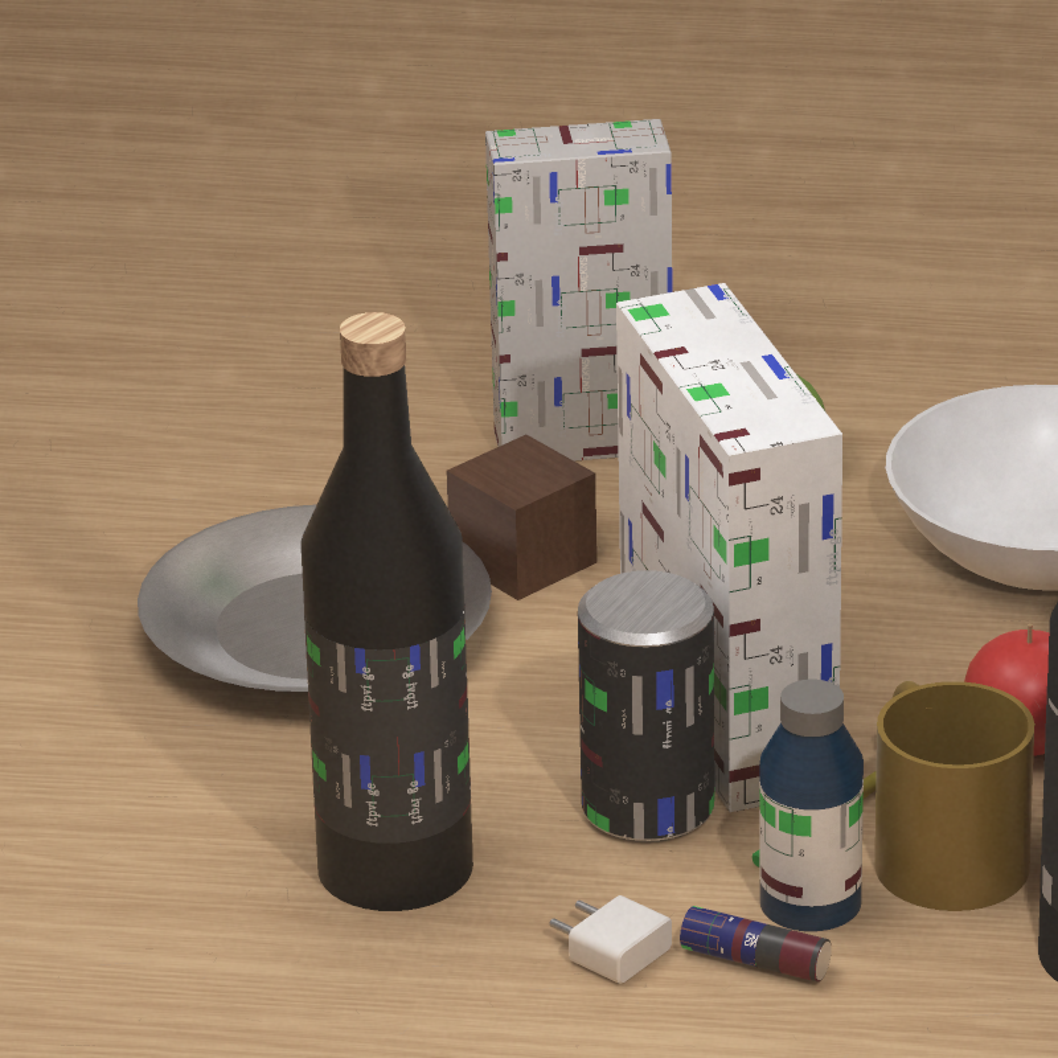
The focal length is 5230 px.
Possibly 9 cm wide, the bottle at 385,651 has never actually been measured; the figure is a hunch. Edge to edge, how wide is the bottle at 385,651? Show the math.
Distance ≈ 246.2 cm
Endpoints: (304, 614), (463, 608)
Span in pixels = √((463 - 304)² + (614 - 608)²) = 159 px
Actual span = distance × span in pixels / focal length = 246.2 × 159 / 5230 = 7.5 cm
